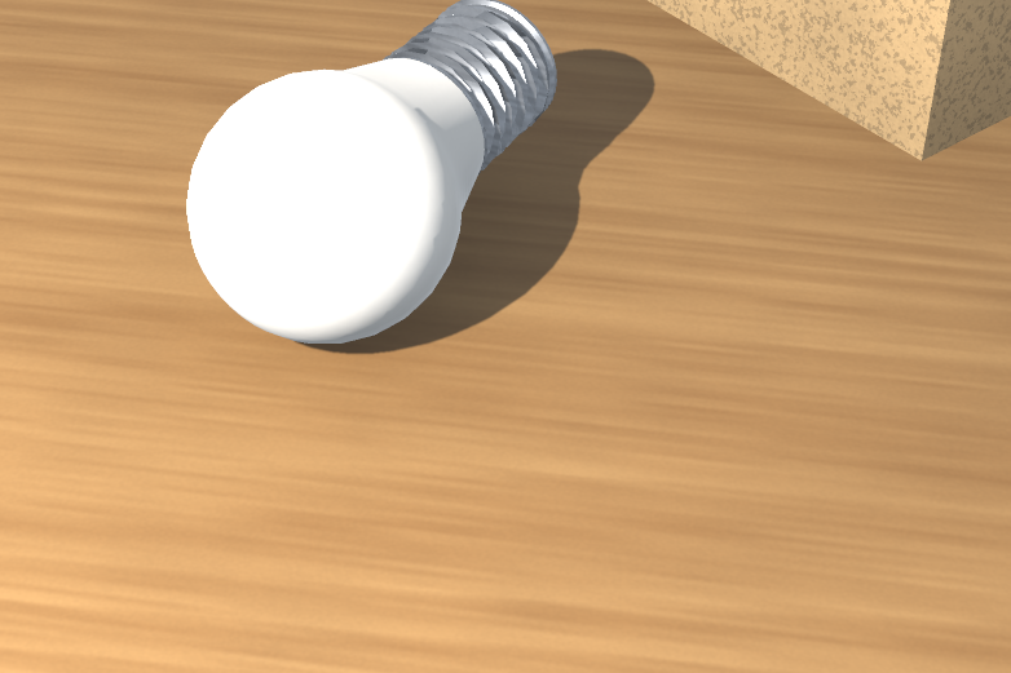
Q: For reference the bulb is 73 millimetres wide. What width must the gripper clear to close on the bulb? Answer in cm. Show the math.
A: True size ≈ 7.3 cm, as given
So the width is 7.3 cm.
